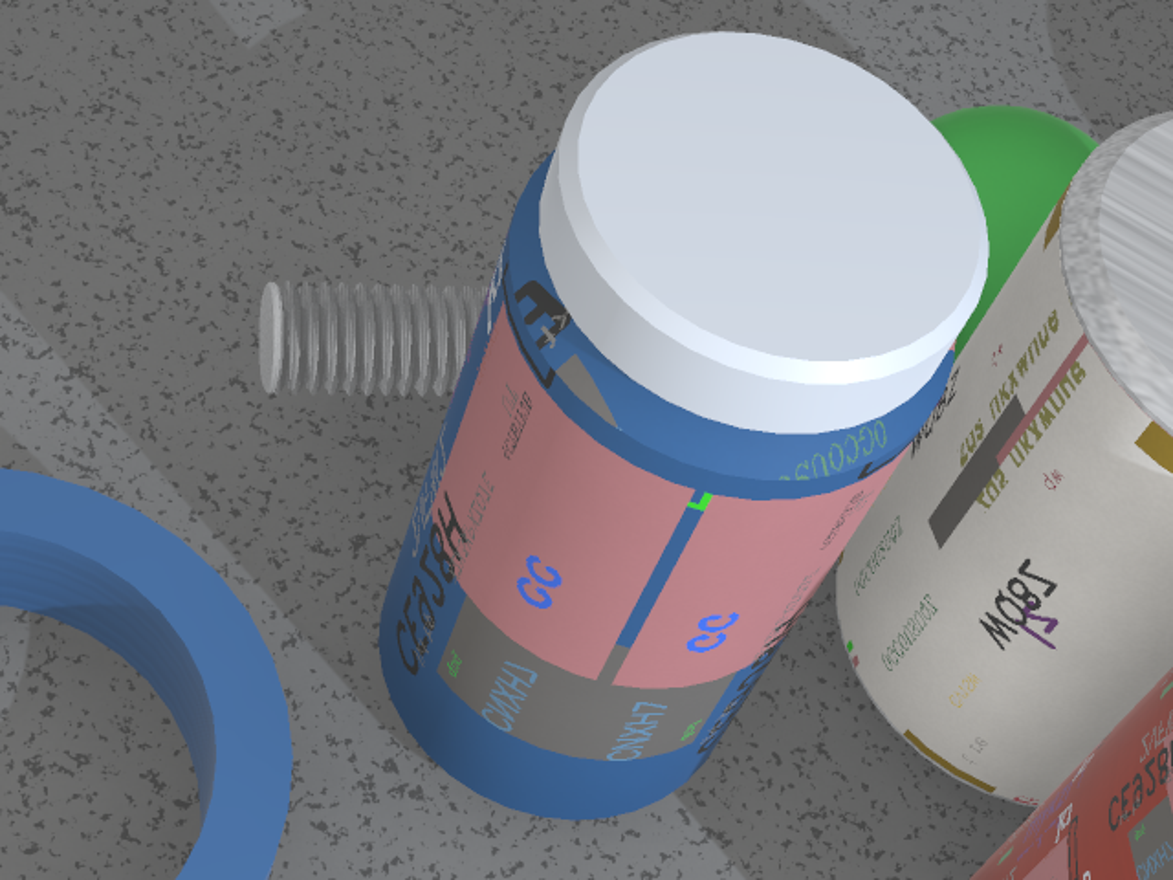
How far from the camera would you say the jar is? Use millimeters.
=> 284 mm
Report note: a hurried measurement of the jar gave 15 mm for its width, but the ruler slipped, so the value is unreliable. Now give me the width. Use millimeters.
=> 59 mm
